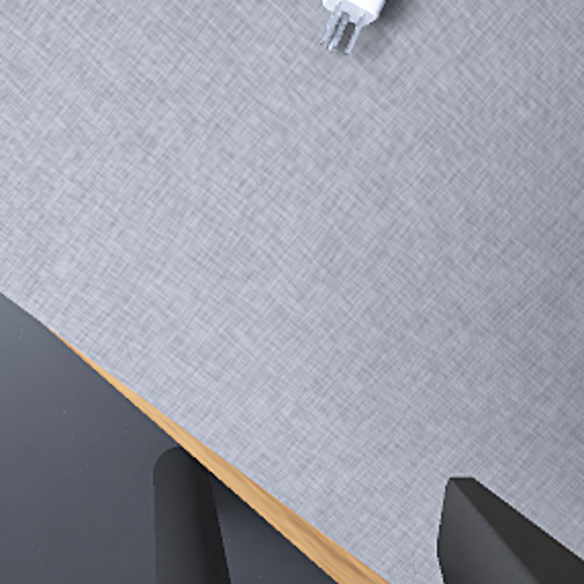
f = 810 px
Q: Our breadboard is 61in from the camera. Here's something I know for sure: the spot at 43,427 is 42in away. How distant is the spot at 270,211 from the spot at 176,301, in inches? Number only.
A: 2.3
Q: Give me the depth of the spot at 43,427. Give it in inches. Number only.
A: 42
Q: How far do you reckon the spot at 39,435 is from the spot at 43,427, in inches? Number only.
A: 0.5
